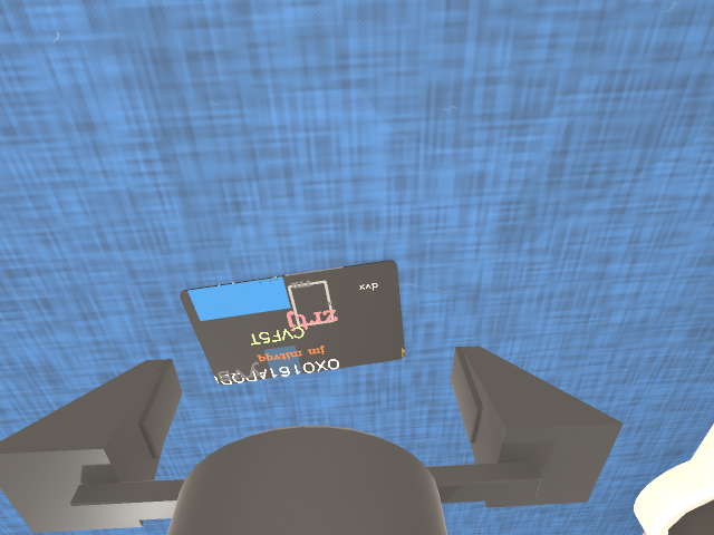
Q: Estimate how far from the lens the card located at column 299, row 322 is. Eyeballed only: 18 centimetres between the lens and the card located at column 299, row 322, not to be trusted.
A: Its depth is about 18.5 centimetres.
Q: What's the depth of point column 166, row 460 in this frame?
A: Estimated at 23.1 centimetres.
